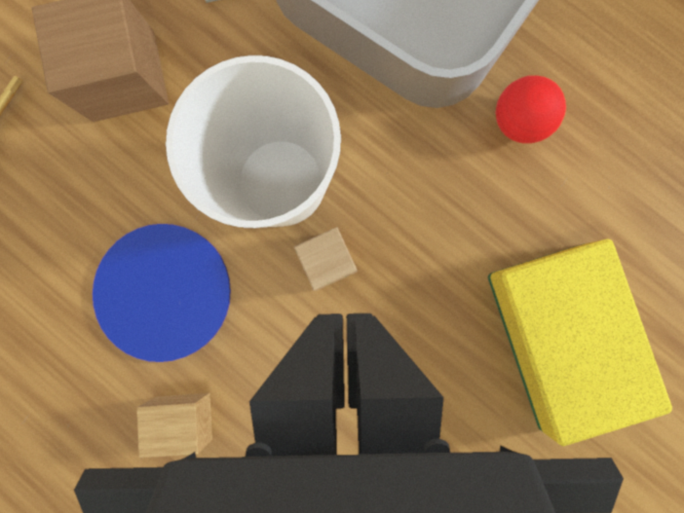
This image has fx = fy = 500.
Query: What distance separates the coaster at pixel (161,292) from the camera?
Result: Roughly 31.9 cm
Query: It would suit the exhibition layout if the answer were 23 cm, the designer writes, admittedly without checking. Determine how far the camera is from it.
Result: Roughly 31.9 cm
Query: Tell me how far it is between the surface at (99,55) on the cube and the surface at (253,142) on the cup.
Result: Roughly 9.6 cm
